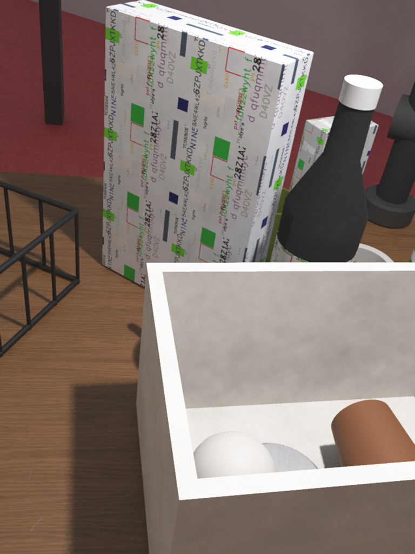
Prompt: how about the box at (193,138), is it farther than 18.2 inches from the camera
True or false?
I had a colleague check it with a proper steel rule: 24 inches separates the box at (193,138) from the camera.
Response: true

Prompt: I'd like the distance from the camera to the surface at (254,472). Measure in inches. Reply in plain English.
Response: The depth of the surface at (254,472) is 17.3 inches.

